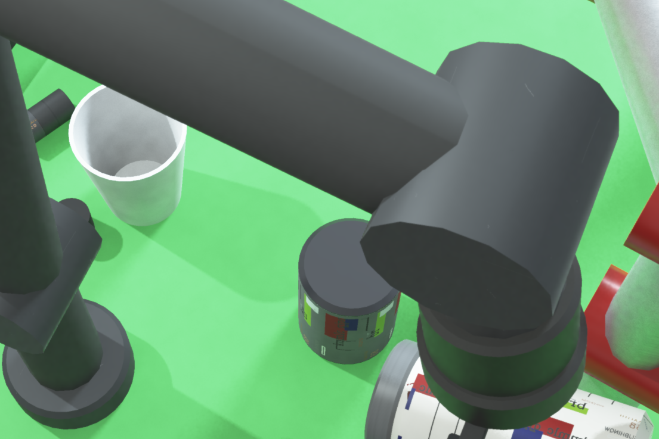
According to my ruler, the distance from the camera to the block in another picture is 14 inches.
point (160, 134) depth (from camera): 38.4 inches
